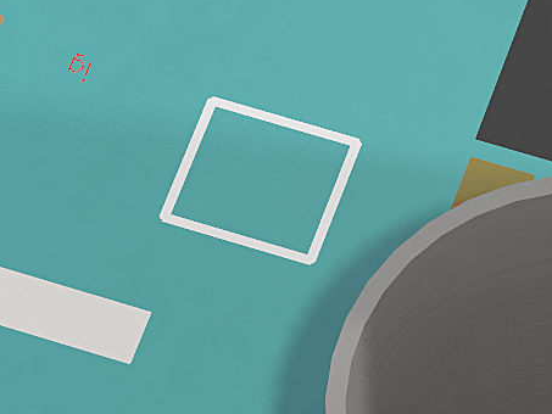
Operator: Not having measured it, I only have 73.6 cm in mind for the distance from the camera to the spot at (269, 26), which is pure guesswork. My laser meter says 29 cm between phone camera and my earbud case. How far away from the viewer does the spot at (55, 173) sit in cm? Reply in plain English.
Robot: About 79.8 cm.
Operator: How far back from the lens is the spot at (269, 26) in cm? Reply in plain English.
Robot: It's 81.1 cm away.
